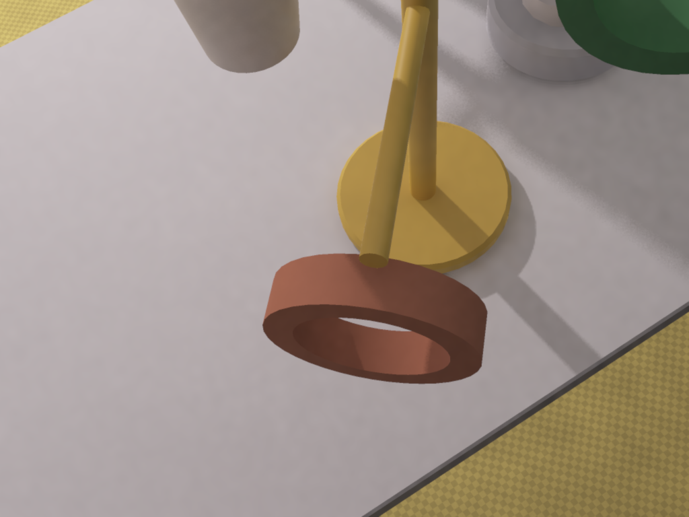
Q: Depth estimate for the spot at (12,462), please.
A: Relative to the camera, the spot at (12,462) sits at a depth of 49.8 centimeters.
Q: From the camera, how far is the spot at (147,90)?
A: The spot at (147,90) has a depth from the camera of 62.5 centimeters.
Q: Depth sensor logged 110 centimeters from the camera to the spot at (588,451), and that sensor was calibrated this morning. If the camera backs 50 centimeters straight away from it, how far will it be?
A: That comes to 160 centimeters.
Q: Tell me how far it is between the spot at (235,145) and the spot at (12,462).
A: A string stretched from the spot at (235,145) to the spot at (12,462) would measure 27.2 centimeters.
